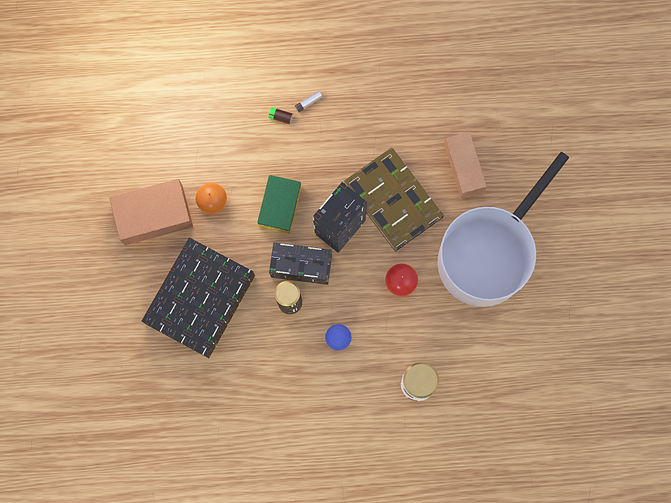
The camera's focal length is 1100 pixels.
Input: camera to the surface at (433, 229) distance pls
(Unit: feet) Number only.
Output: 8
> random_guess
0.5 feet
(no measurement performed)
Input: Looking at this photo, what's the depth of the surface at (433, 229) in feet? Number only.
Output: 8
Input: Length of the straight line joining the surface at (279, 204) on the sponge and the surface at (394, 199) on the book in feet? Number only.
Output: 0.8
